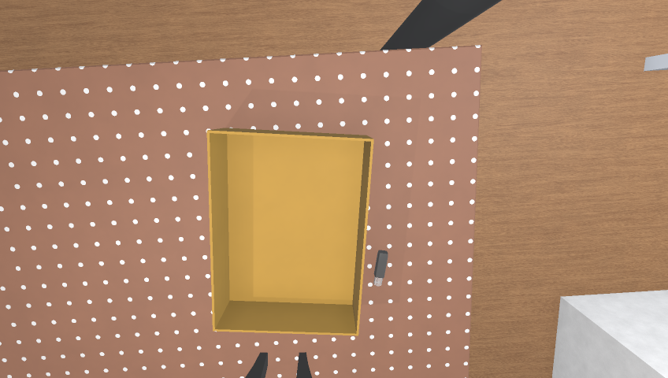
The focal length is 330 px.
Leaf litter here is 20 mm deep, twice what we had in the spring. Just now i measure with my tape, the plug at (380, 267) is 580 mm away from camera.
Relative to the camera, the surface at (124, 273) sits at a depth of 587 mm.
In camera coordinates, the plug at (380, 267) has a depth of 580 mm.
